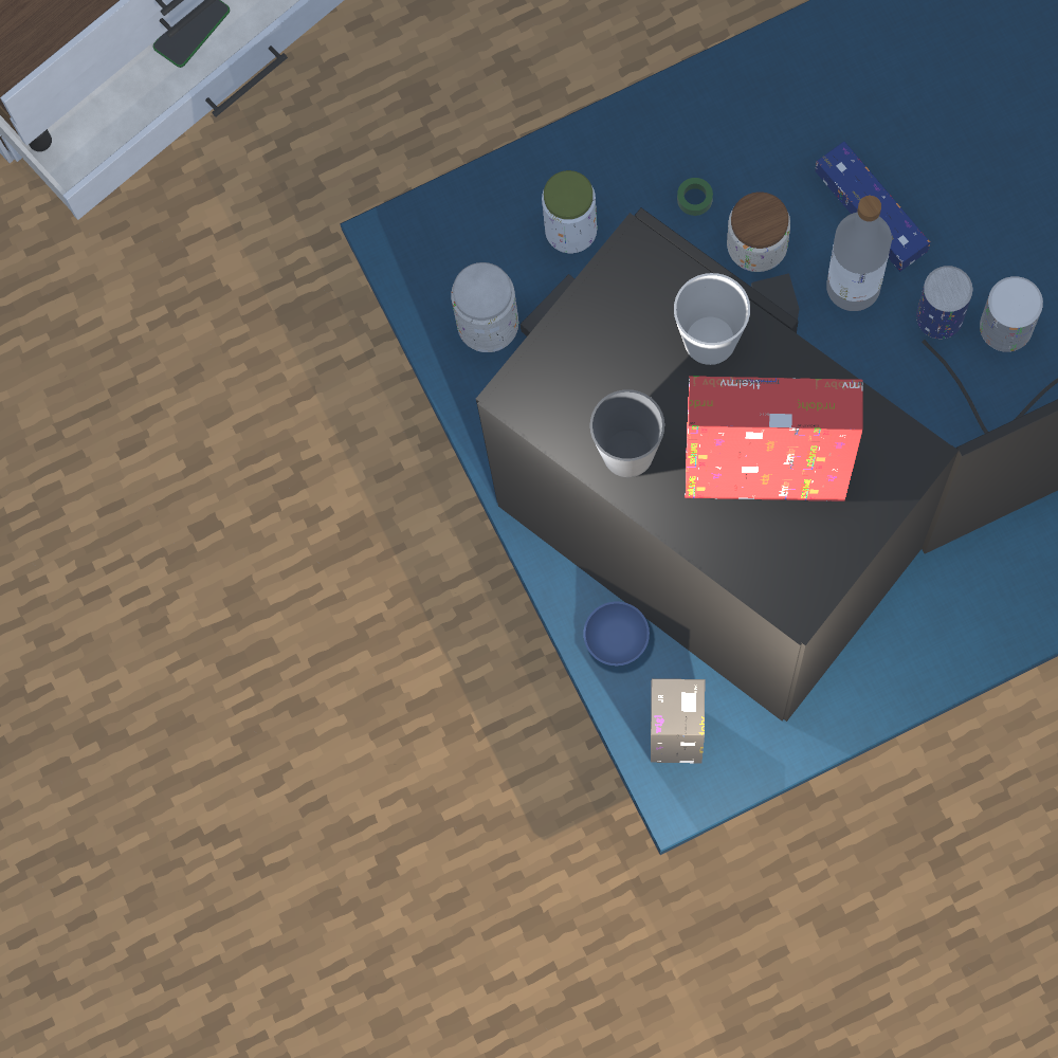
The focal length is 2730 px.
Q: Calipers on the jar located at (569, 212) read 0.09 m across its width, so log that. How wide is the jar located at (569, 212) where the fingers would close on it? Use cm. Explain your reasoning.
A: Physical size ≈ 9.0 cm (given)
So the width is 9.0 cm.
